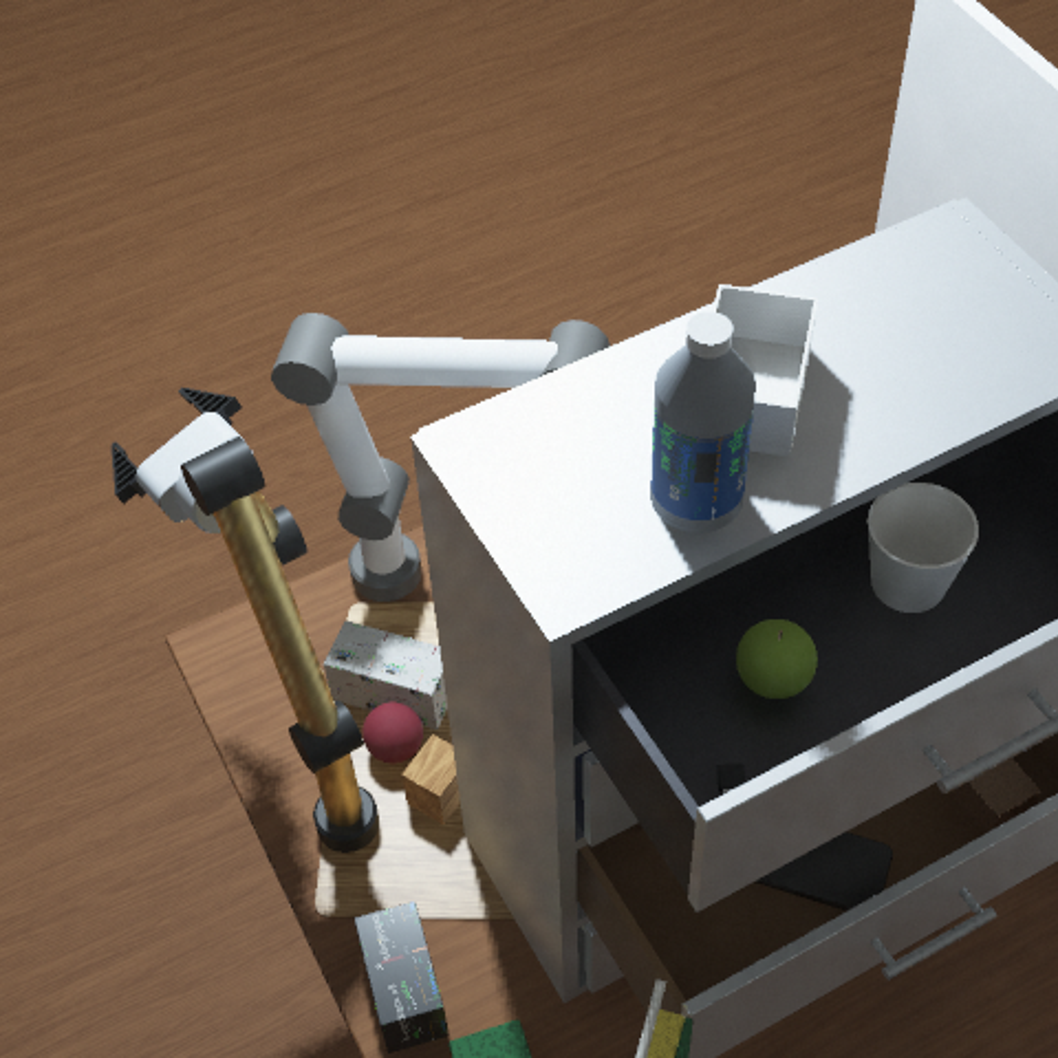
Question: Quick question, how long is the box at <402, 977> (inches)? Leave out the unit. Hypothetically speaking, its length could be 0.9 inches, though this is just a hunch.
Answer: 5.2

